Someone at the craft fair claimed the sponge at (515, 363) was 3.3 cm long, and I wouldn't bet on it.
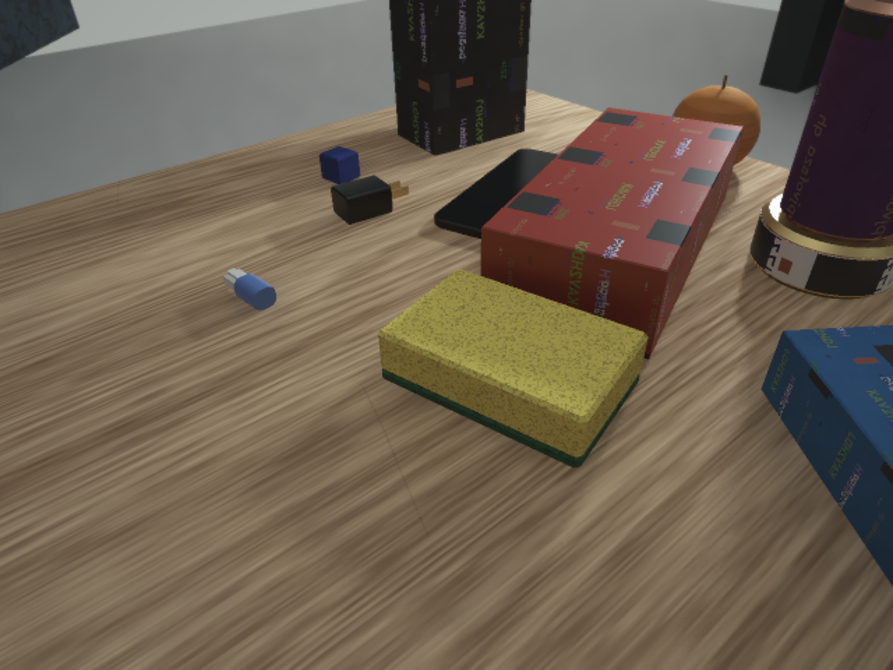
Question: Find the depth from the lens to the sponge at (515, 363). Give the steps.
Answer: Real size ≈ 11.5 cm
Edges: (410, 307), (619, 405)
Size in the image = sqrt((619 - 410)^2 + (405 - 307)^2) = 231 px
Focal length ≈ 640 px
Depth = focal length * real size / size in the image = 640 * 11.5 / 231 = 31.9 cm
